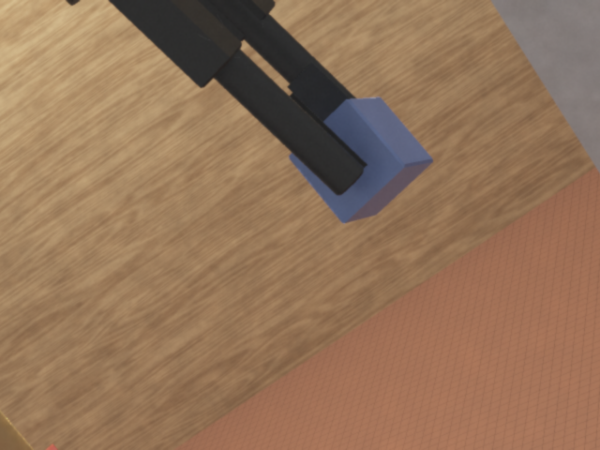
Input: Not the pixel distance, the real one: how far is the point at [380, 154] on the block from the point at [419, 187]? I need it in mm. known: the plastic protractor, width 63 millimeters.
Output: 3033
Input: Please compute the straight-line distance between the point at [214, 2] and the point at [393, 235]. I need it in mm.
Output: 3031
